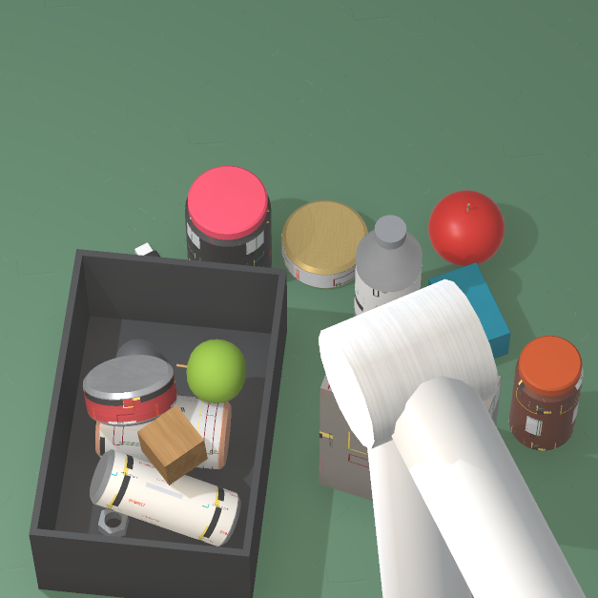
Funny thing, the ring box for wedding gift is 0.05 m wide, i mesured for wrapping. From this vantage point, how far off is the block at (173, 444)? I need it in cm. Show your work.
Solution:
Real span ≈ 5.1 cm
Opposite edges: (150, 460), (195, 429)
Span in pixels = √((195 - 150)² + (460 - 429)²) = 55 px
Focal length ≈ 3160 px
Distance = focal length · real span / span in pixels = 3160 · 5.1 / 55 = 293.0 cm
